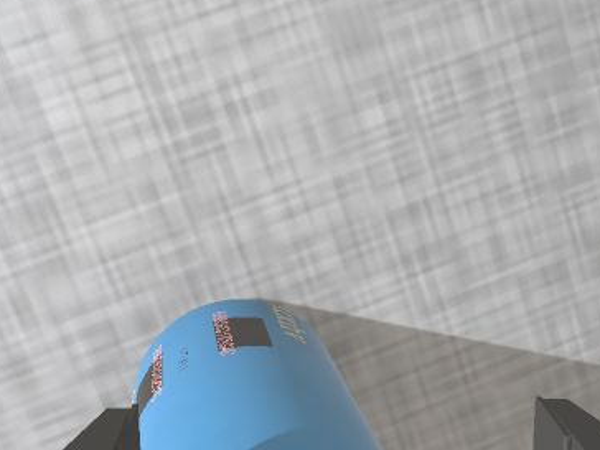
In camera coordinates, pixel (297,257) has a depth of 276 millimeters.
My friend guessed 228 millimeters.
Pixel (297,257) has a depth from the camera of 276 millimeters.
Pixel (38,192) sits 259 millimeters from the camera.
